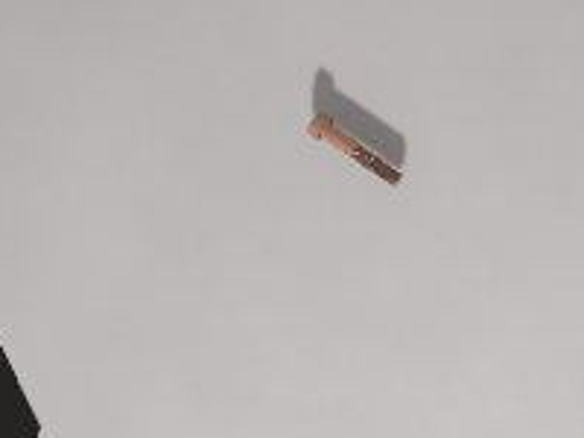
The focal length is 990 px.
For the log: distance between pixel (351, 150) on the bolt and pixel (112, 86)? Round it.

Just about 5 cm.

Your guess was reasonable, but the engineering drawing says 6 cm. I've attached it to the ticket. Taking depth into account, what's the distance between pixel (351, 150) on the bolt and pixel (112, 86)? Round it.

6 cm

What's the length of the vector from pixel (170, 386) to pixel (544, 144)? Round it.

It comes to 11 cm.

